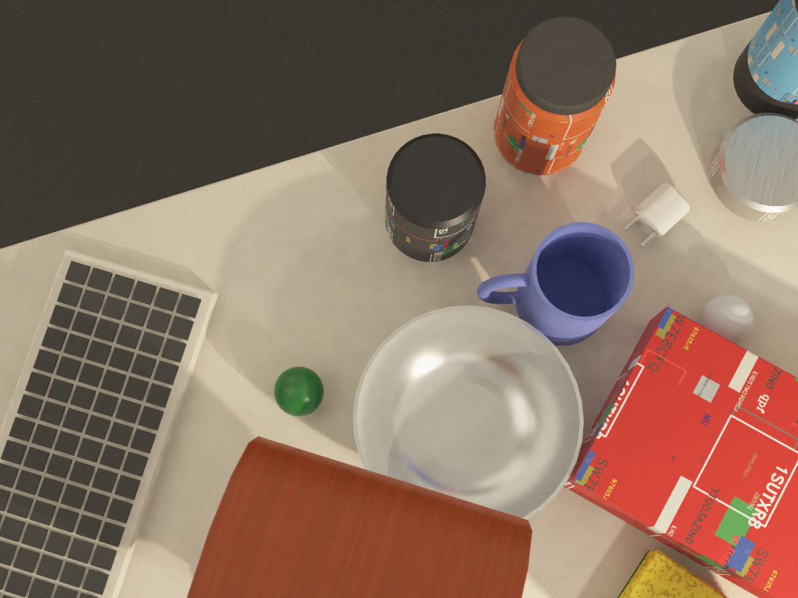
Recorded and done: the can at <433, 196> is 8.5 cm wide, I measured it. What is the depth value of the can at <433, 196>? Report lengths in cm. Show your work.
Actual size = 8.5 cm (given)
Edges: (385, 196), (482, 199)
Apparent size = √((482 - 385)² + (199 - 196)²) = 97 px
Focal length ≈ 1200 px
Distance = focal length × actual size / apparent size = 1200 × 8.5 / 97 = 105.2 cm
